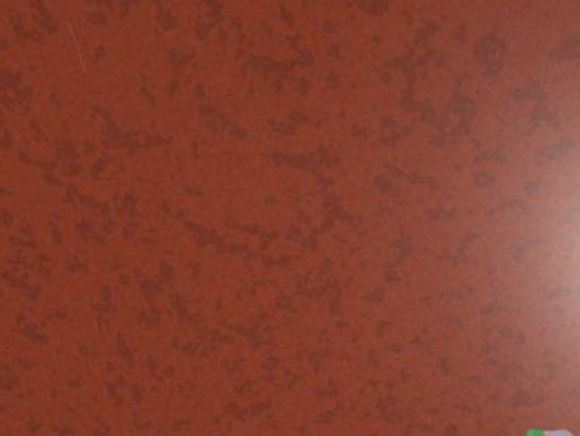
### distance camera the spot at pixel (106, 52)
About 199 millimeters

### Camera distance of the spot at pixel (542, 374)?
About 241 millimeters

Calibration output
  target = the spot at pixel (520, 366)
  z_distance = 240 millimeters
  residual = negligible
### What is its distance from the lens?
240 millimeters

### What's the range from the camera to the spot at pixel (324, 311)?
About 234 millimeters

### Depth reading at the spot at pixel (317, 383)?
About 248 millimeters

